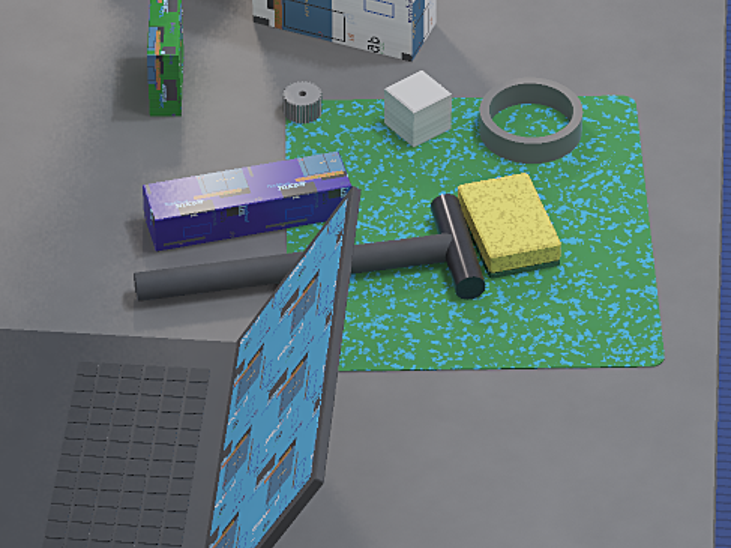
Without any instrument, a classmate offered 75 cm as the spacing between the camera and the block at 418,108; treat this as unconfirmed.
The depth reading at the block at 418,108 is 358 cm.
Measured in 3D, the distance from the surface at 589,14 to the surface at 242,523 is 80 cm.
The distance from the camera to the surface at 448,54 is 371 cm.
